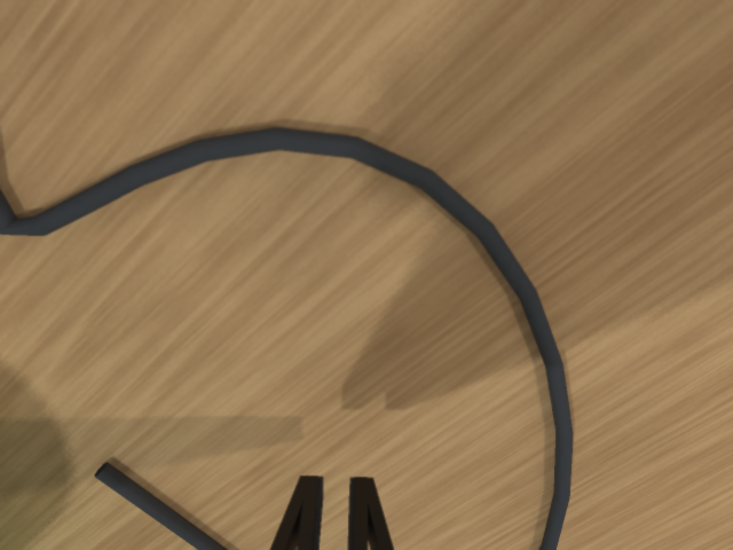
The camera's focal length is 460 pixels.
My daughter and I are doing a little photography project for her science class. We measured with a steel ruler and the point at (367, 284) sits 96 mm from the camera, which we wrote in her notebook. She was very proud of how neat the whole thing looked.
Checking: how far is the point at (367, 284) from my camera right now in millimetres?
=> 96 mm
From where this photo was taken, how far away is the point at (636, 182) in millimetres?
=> approx. 89 mm
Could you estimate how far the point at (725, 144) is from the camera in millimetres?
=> approx. 86 mm
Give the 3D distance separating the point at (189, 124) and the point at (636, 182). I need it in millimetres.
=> approx. 84 mm
